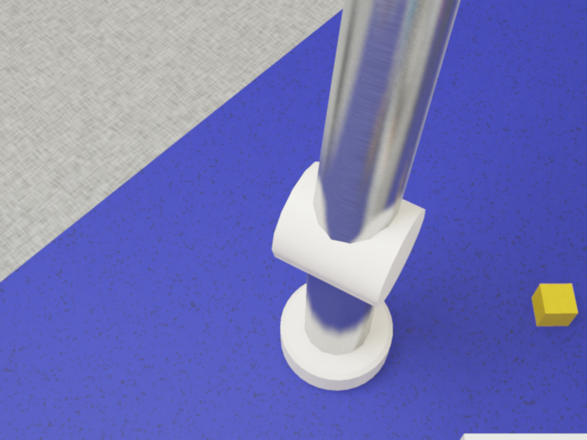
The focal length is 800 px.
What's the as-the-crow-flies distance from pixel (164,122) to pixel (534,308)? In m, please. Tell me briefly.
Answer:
1.434 m
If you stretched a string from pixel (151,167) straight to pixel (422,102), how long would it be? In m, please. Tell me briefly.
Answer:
Roughly 0.447 m in a straight line.
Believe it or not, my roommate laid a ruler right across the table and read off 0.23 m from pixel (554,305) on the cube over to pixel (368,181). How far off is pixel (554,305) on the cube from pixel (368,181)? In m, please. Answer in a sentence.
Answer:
No need to estimate: it's 0.23 m.
